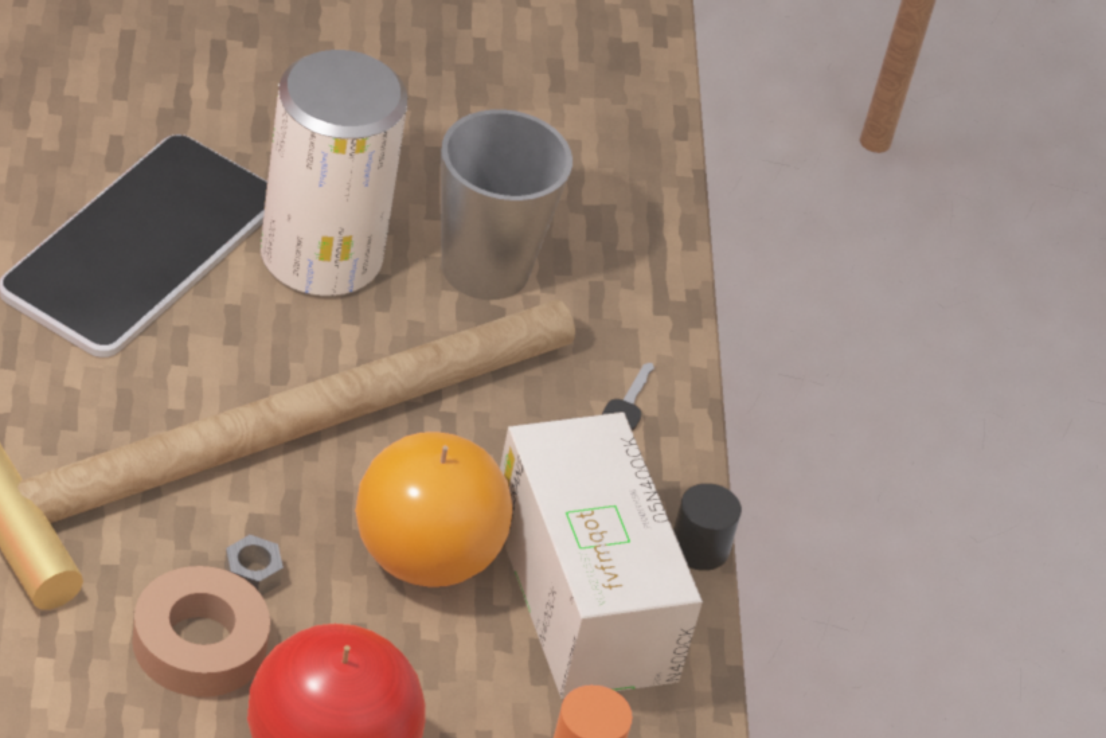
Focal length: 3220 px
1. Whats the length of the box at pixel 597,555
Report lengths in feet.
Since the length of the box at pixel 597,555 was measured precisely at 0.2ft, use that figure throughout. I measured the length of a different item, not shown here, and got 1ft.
0.2ft
